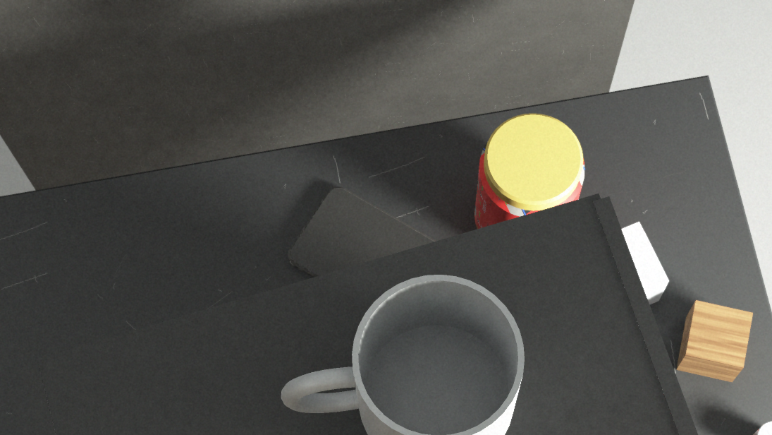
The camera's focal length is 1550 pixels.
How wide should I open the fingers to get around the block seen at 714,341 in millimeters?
46 millimeters
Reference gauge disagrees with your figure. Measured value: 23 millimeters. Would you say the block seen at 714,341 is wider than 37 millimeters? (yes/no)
no
